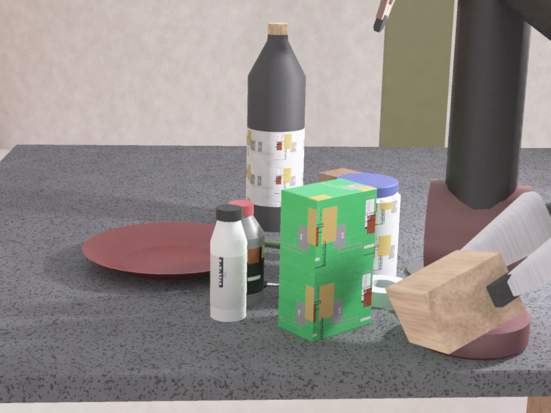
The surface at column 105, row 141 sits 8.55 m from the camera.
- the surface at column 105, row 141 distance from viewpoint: 8.55 m.
